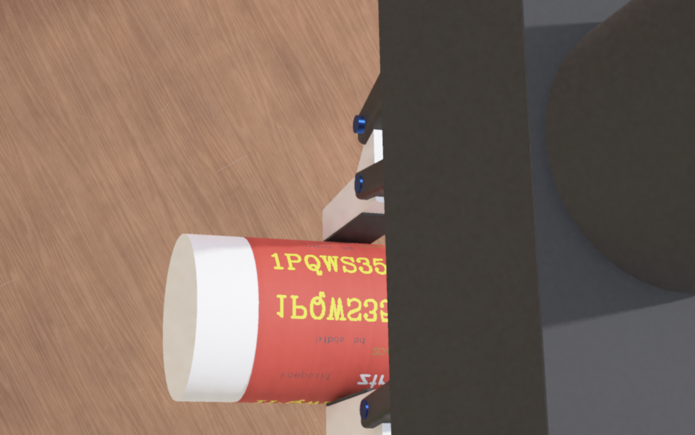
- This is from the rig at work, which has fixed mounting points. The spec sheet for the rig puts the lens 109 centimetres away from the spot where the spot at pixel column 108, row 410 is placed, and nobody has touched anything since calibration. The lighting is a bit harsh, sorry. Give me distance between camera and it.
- The depth is 109 centimetres.
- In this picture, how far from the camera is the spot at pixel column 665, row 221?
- The camera is 15 centimetres from the spot at pixel column 665, row 221.
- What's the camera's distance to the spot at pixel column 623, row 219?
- The depth is 15 centimetres.
